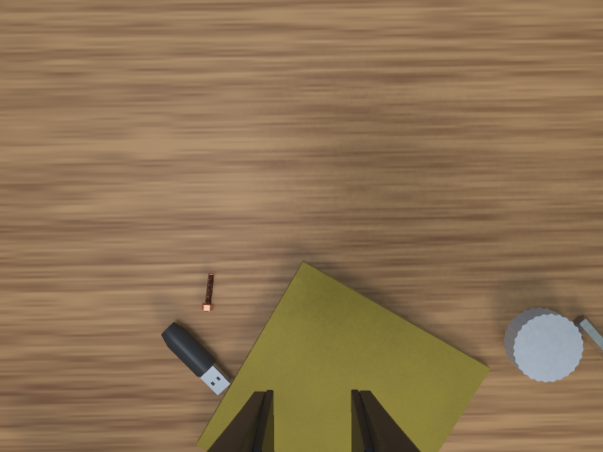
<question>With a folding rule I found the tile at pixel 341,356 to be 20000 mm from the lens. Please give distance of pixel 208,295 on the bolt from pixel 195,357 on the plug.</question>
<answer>approximately 28 mm</answer>
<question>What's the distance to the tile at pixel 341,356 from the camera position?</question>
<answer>That 20000 mm doesn't fit this picture. I'd estimate 244 mm.</answer>
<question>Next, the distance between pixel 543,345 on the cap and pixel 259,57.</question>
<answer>approximately 183 mm</answer>
